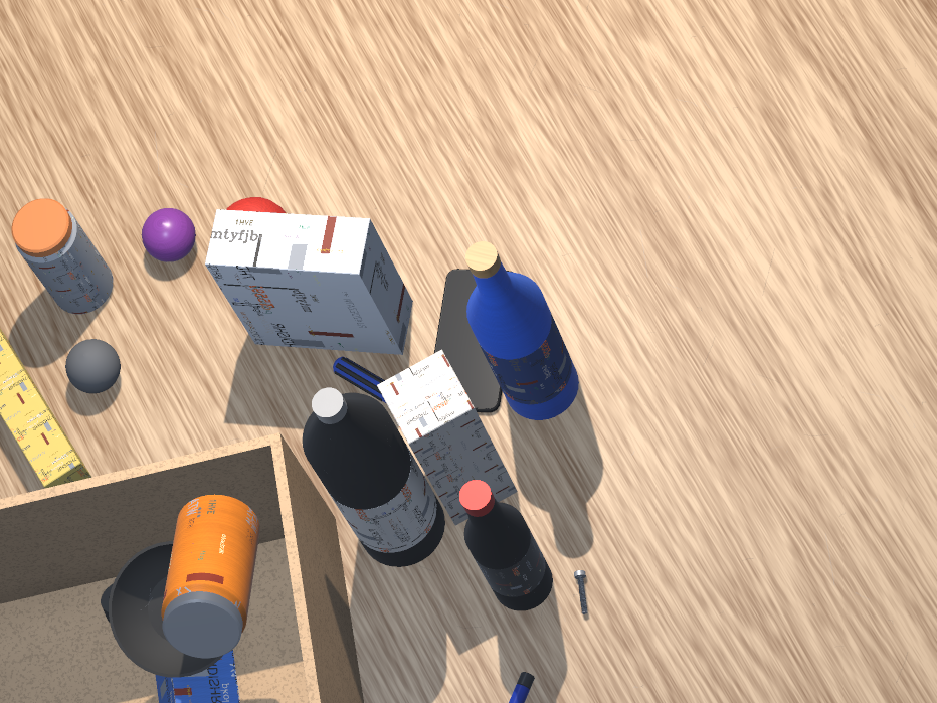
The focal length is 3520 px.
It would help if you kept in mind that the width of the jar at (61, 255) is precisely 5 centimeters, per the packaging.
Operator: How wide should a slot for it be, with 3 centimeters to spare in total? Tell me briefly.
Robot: It works out to 8 centimeters.
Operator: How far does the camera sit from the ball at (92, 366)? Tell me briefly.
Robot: The ball at (92, 366) sits 279 centimeters from the camera.
